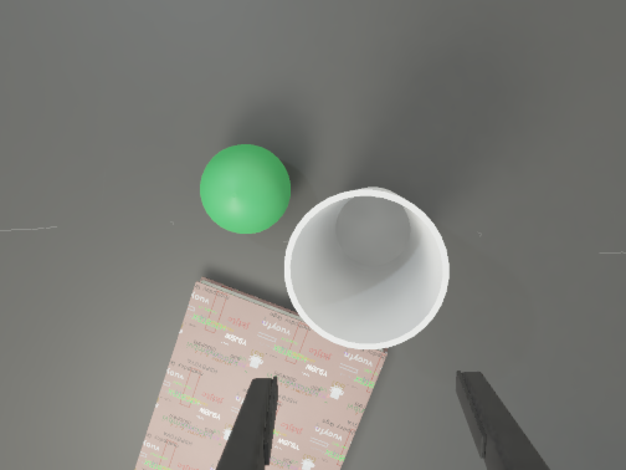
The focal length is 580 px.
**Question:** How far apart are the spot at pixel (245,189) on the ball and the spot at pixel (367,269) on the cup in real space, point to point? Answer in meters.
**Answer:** Straight line: 0.101 meters.

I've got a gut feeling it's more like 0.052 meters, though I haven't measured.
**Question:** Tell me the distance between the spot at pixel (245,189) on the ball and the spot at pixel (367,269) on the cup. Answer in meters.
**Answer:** About 0.101 meters.

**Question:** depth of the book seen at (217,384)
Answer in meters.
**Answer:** I'd say 0.417 meters.

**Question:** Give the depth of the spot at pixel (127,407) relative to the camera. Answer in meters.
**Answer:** Estimated at 0.445 meters.

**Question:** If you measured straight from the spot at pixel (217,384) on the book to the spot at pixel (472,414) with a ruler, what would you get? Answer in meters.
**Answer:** It's about 0.29 meters.

